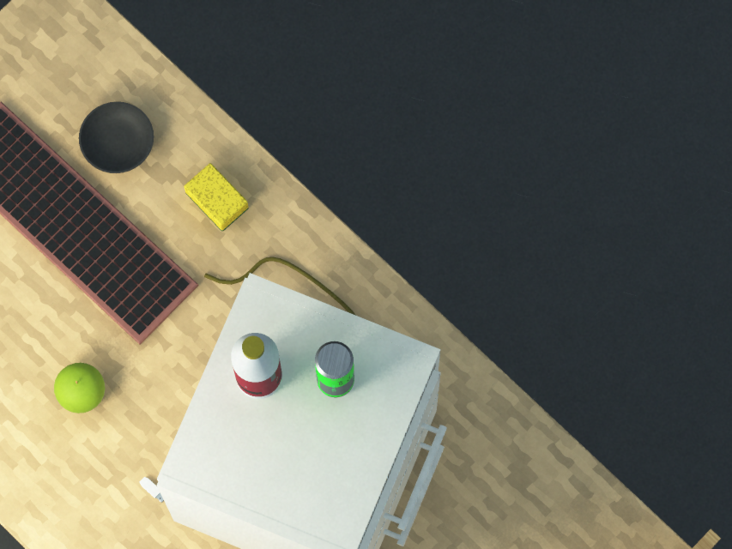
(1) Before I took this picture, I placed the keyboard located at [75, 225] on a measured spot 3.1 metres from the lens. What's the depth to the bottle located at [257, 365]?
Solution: 2.7 metres.
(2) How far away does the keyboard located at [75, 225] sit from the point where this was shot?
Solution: 3.1 metres.
